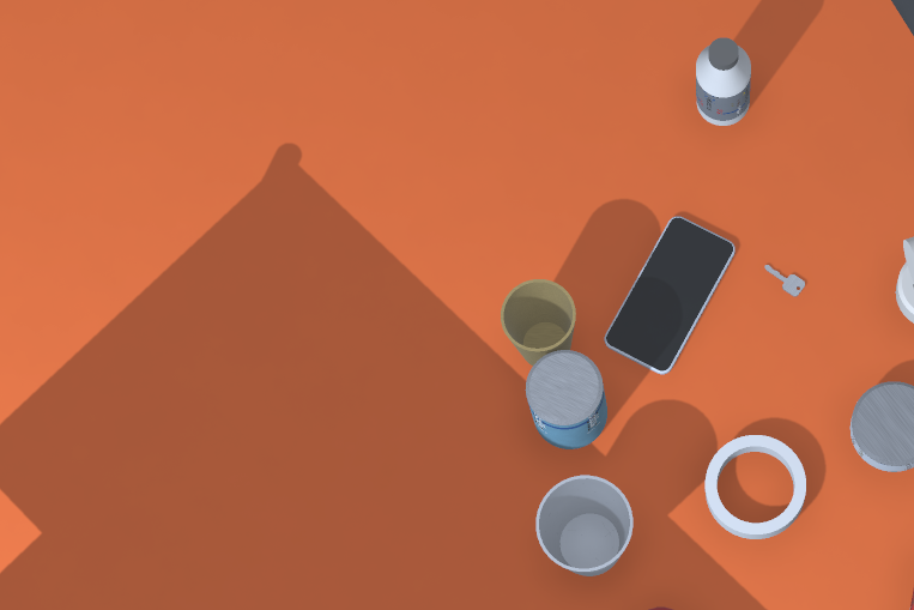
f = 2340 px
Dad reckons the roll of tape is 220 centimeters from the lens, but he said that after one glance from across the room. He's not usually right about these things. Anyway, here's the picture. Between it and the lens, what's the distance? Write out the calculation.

Physical size: about 9.7 cm
Edge pixels: (706, 487), (805, 487)
Size in the image = 805 - 706 = 99 px
Distance from the camera = focal length * physical size / size in the image = 2340 * 9.7 / 99 = 229.3 cm
